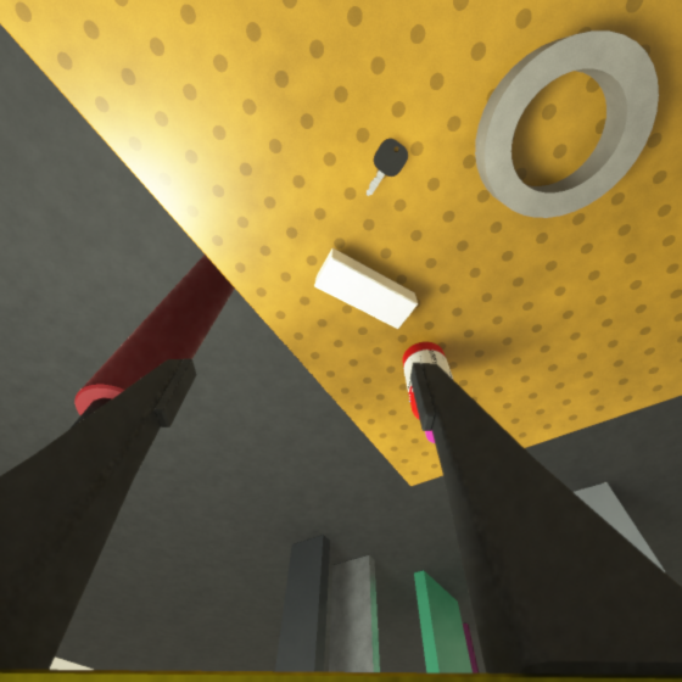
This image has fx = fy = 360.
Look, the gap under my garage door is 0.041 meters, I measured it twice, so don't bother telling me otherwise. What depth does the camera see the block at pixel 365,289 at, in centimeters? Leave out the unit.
32.3
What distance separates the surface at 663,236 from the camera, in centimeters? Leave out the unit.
31.5
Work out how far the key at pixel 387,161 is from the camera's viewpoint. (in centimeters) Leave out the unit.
28.3
